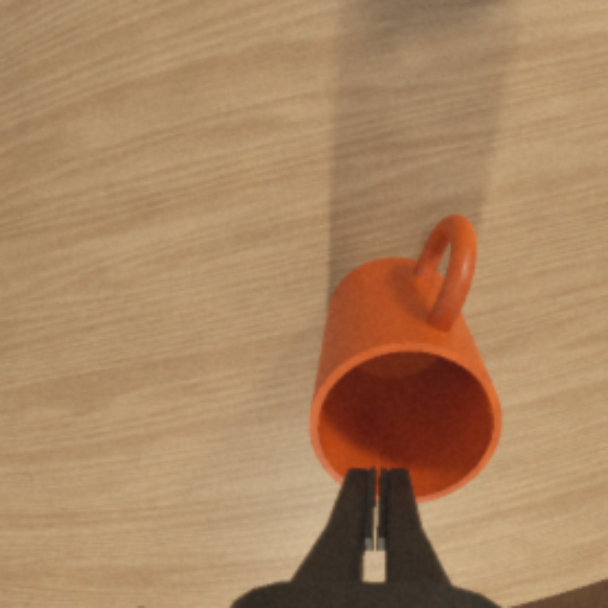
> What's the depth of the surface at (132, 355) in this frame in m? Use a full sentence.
Measured from the camera, the surface at (132, 355) is 0.326 m away.
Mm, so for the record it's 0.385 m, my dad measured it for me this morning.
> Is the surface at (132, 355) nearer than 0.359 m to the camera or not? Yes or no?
No.
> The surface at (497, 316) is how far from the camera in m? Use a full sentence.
Measured from the camera, the surface at (497, 316) is 0.349 m away.
